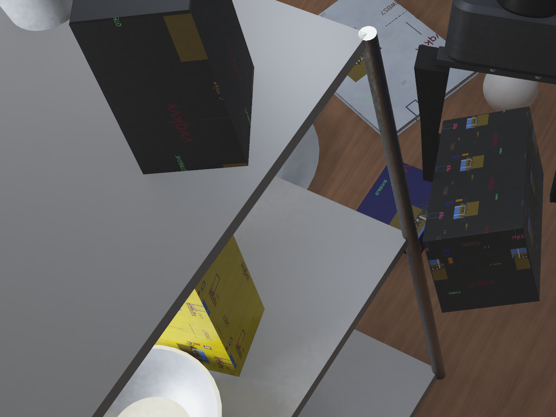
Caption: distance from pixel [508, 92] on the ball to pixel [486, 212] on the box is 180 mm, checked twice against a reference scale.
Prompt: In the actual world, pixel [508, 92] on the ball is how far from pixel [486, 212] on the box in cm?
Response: 18 centimetres

